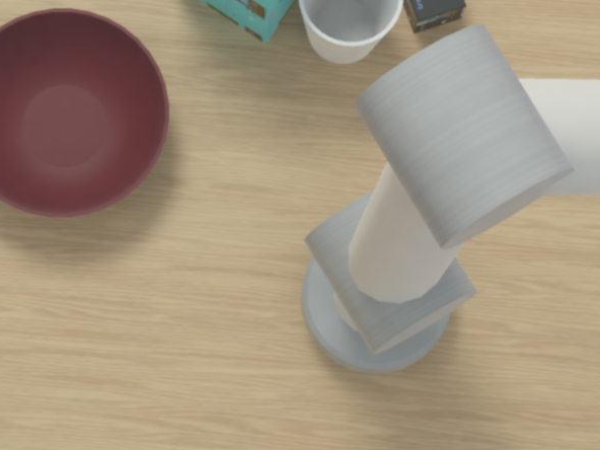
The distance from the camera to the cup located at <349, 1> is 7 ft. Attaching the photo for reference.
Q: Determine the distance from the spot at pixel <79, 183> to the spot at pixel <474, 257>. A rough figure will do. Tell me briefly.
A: Straight line: 1 ft.
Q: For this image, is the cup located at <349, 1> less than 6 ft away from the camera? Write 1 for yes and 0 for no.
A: 0
